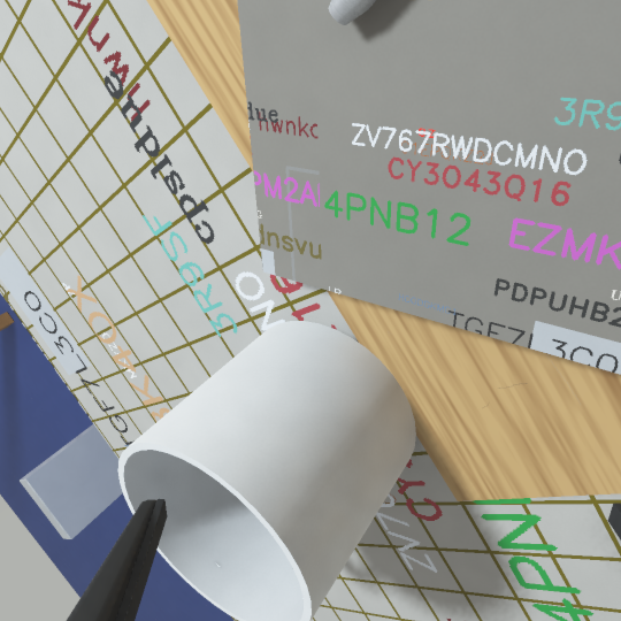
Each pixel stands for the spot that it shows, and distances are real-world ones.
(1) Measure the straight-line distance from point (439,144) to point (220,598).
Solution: about 19 centimeters
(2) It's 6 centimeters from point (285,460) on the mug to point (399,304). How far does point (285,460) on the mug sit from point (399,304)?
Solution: 6 centimeters
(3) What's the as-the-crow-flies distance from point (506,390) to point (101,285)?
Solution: about 21 centimeters
